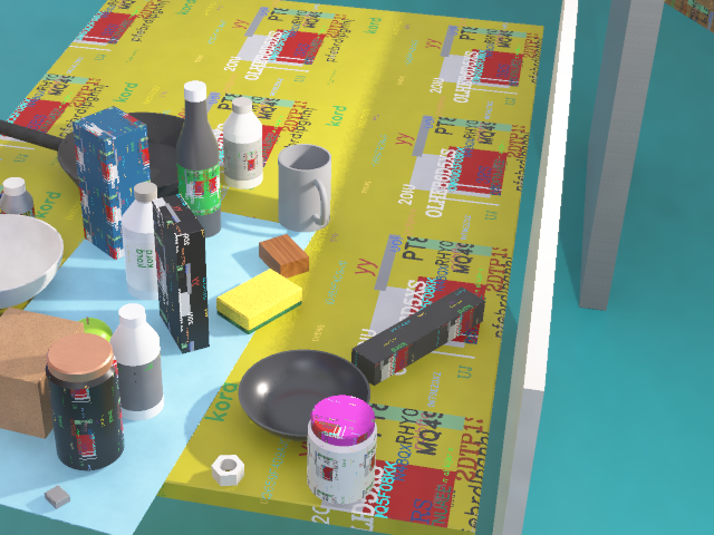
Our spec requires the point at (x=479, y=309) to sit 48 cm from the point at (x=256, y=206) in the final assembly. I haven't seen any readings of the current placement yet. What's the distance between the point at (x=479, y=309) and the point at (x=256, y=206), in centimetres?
Roughly 42 cm.
